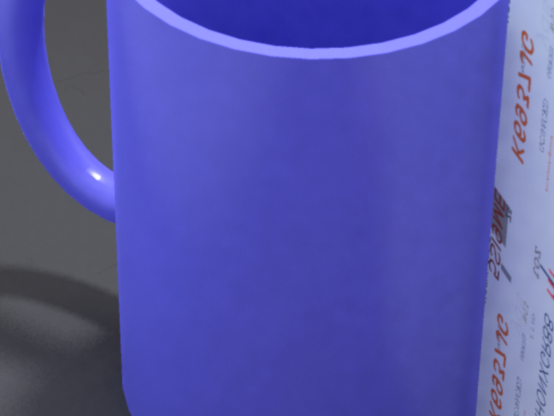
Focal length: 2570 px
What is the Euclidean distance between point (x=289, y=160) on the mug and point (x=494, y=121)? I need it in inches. 1.7
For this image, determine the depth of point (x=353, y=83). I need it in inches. 17.8
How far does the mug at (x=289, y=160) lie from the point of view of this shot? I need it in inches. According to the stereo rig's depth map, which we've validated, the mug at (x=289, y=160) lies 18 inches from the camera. 18
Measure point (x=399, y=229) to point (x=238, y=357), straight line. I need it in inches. 1.7
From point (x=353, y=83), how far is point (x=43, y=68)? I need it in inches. 4.3
